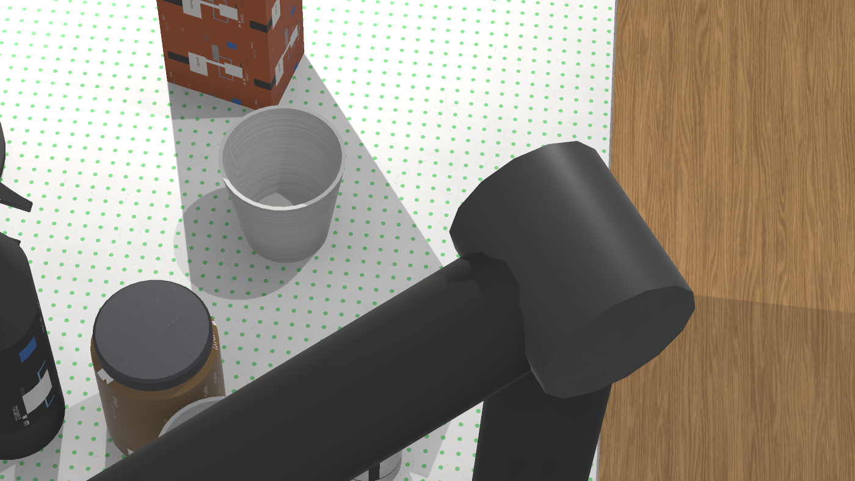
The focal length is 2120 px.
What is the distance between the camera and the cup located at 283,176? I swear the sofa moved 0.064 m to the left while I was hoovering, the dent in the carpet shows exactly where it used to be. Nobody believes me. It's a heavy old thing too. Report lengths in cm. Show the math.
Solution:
Physical size ≈ 8.8 cm
Opposite edges: (232, 202), (345, 159)
Size in pixels = √((345 - 232)² + (202 - 159)²) = 121 px
Distance from the camera = focal length × physical size / size in pixels = 2120 × 8.8 / 121 = 154.2 cm
